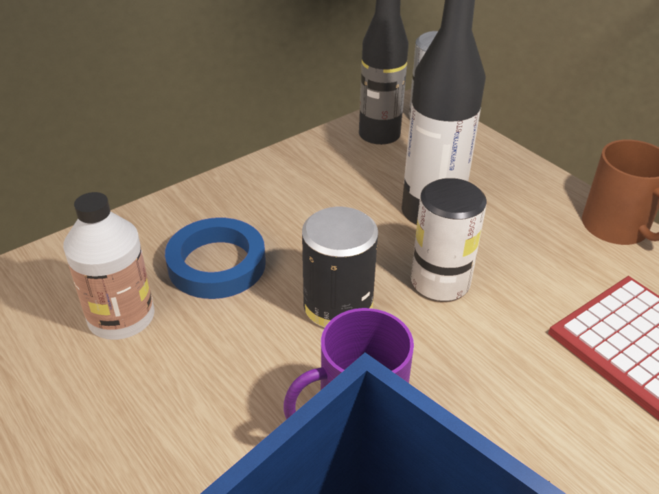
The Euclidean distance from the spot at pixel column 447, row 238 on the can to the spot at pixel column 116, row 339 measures 35 cm.
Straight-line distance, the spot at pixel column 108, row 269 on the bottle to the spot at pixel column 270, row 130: 167.5 cm.
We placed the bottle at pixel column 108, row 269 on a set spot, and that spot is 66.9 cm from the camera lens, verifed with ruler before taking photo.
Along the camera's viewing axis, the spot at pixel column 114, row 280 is 67.9 cm out.
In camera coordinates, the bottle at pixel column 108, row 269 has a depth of 66.9 cm.
